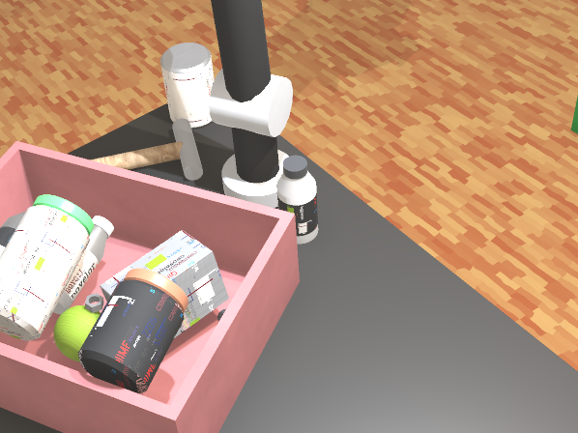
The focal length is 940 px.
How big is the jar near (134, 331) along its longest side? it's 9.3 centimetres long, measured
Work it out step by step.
Real span ~ 9.3 cm (as stated)
Answer: 9.3 cm
